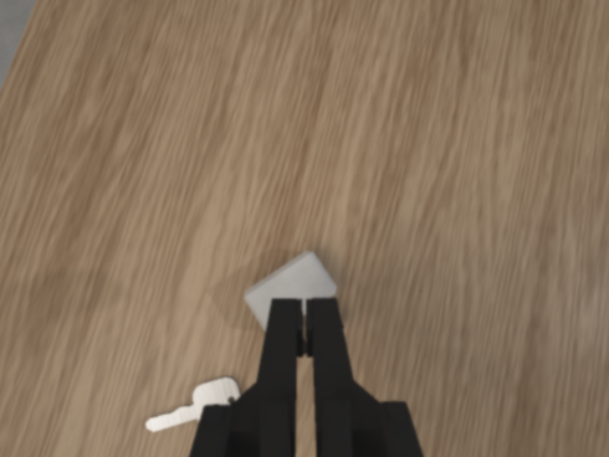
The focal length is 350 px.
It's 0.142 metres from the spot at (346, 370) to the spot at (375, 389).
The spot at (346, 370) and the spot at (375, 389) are 0.142 metres apart.
